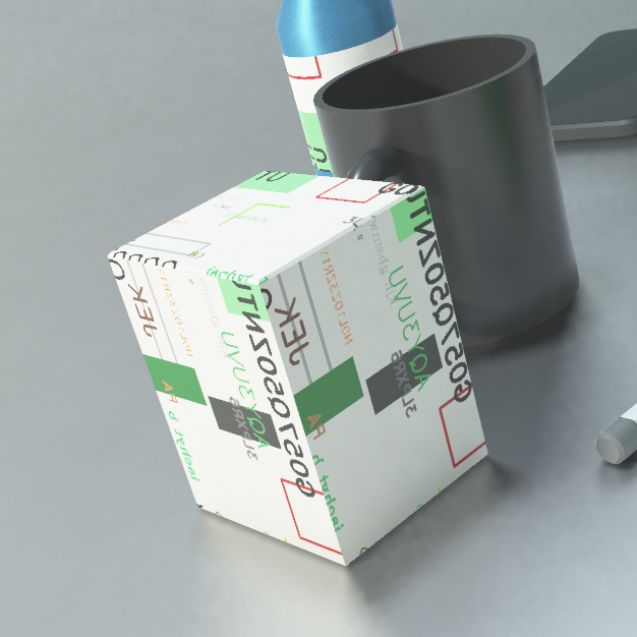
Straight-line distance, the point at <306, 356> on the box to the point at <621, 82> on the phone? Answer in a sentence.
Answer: It comes to 35.2 centimetres.
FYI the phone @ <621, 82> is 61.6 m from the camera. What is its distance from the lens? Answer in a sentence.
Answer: Roughly 61.6 centimetres. The 61.6 m figure must have the wrong number or unit.
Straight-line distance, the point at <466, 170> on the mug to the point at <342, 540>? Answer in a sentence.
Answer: It's about 13.1 centimetres.
